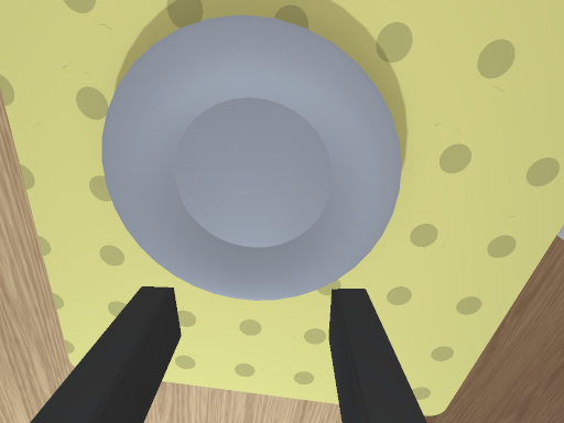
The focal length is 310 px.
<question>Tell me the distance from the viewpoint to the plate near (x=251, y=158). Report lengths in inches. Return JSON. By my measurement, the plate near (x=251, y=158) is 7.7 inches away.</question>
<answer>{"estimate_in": 7.7}</answer>
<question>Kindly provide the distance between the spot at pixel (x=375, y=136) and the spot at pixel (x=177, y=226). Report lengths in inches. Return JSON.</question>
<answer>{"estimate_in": 5.6}</answer>
